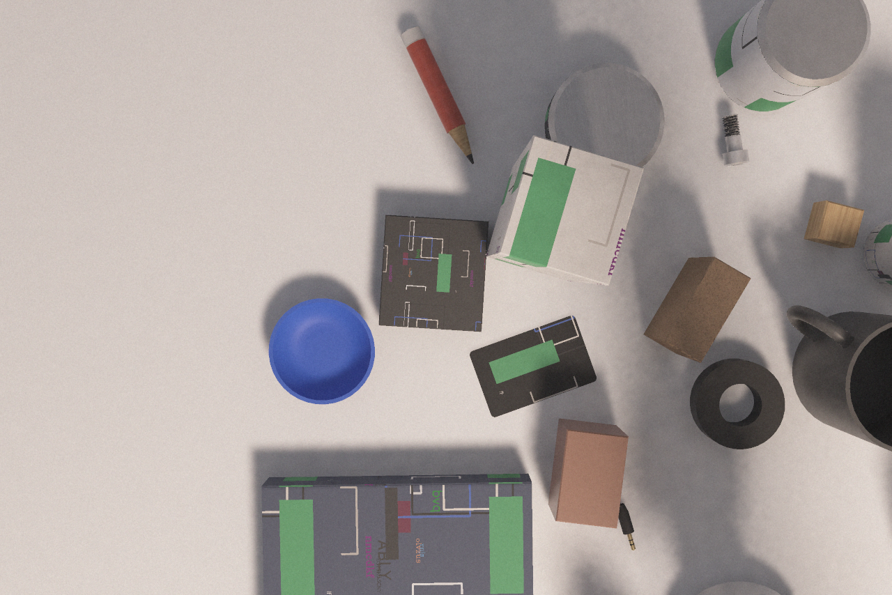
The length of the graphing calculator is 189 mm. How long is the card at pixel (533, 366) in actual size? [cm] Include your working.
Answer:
Depth ≈ 75.1 cm
Edges: (480, 385), (585, 347)
Apparent span = sqrt((585 - 480)^2 + (385 - 347)^2) = 112 px
Focal length ≈ 980 px
True span = depth * apparent span / focal length = 75.1 * 112 / 980 = 8.6 cm
